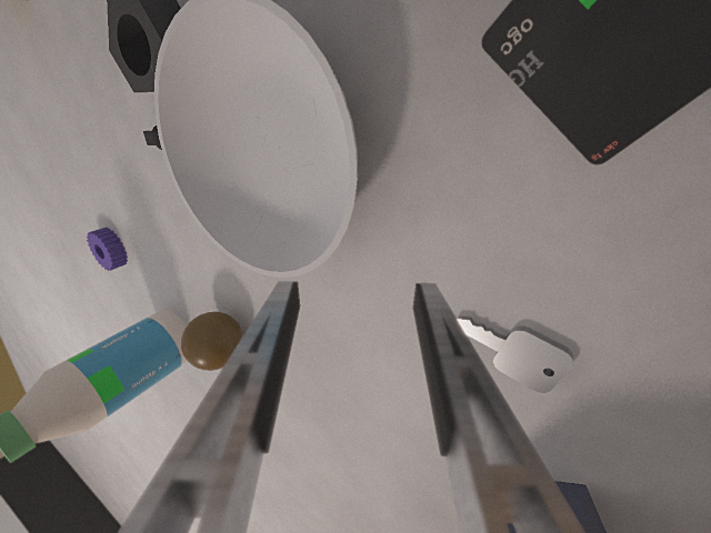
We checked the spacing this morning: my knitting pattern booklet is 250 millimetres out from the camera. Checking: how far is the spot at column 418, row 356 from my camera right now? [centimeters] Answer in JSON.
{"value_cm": 17.9}
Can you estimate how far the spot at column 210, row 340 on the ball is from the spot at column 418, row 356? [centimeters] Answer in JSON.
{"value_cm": 13.3}
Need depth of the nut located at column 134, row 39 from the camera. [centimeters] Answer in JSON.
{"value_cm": 17.6}
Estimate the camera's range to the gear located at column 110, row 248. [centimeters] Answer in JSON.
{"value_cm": 29.4}
